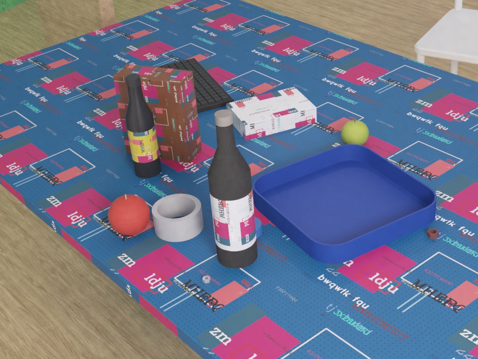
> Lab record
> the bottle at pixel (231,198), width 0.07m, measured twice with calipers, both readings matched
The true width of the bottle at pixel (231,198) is 0.07m.
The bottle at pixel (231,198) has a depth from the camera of 1.33m.
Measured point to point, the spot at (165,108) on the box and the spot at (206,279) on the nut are 0.43m apart.
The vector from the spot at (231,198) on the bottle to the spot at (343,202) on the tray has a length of 0.3m.
